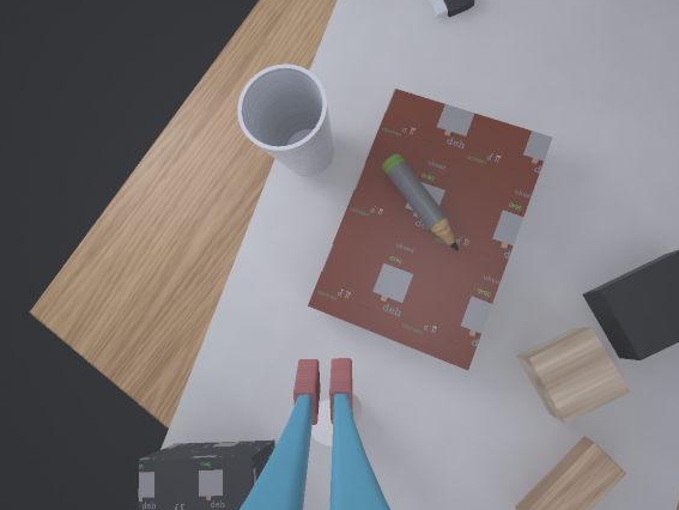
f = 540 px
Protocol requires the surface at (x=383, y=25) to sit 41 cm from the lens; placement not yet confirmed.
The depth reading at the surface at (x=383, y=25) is 49 cm.
